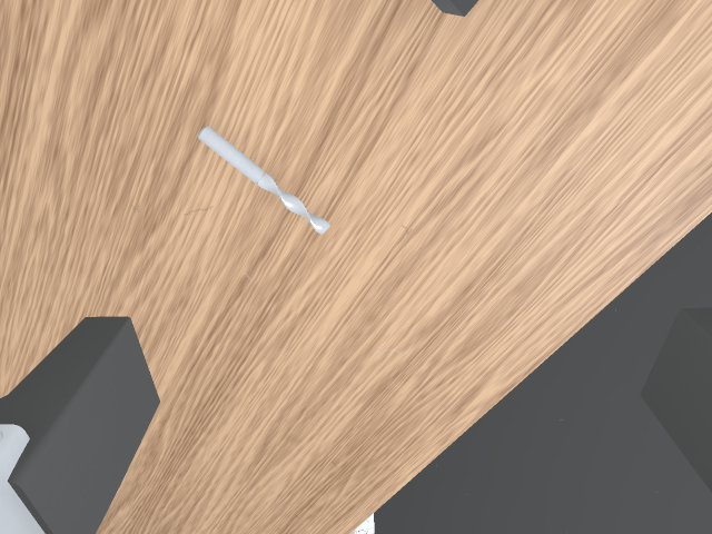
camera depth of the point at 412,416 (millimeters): 241
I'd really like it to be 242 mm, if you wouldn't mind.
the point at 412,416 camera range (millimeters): 241
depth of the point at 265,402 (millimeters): 235
